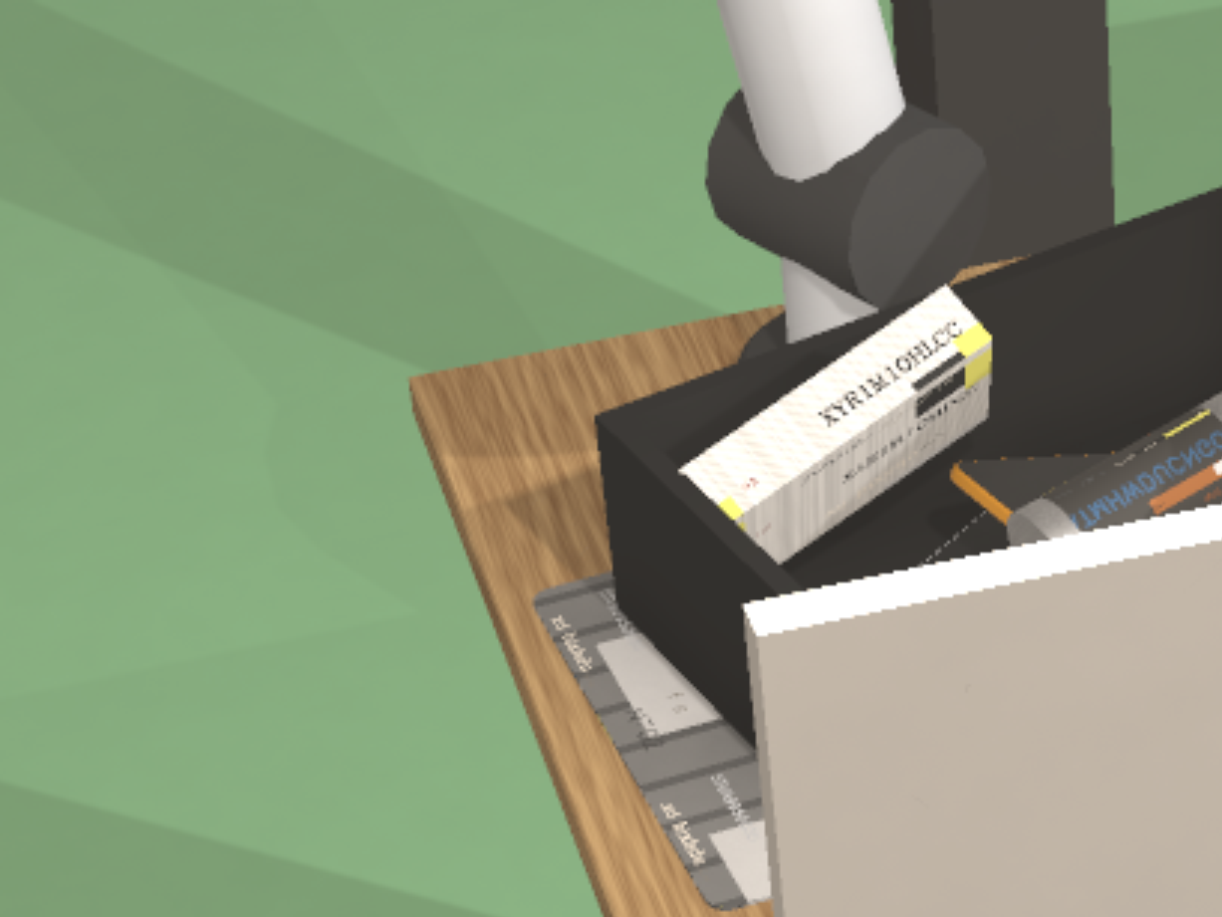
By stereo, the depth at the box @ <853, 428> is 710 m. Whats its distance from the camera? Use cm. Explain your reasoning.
710 m can't be right, so I'll go by the picture.
Real size ~ 16.3 cm
Edges: (730, 516), (989, 334)
Size in pixels = sqrt((989 - 730)**2 + (516 - 334)**2) = 317 px
Focal length ~ 4950 px
Distance = focal length * real size / size in pixels = 4950 * 16.3 / 317 = 254.5 cm
